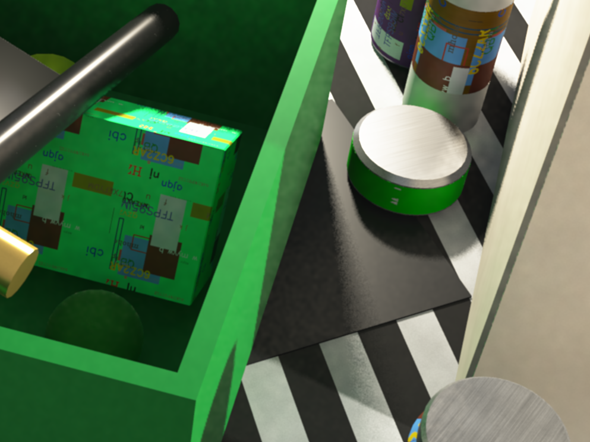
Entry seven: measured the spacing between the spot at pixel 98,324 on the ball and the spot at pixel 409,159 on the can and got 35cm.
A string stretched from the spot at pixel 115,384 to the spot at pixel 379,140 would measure 49.8cm.
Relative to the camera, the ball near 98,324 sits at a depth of 96.5cm.
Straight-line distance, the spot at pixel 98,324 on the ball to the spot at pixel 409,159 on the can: 35cm.
